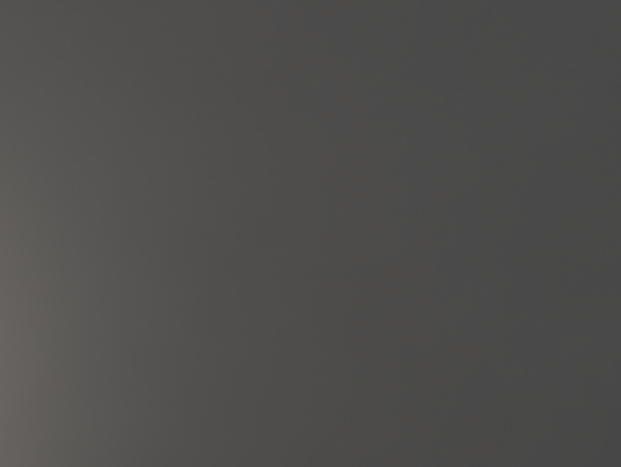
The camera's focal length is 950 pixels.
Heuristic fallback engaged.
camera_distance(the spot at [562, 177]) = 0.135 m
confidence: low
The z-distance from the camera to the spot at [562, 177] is 0.177 m.
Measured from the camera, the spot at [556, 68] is 0.17 m away.
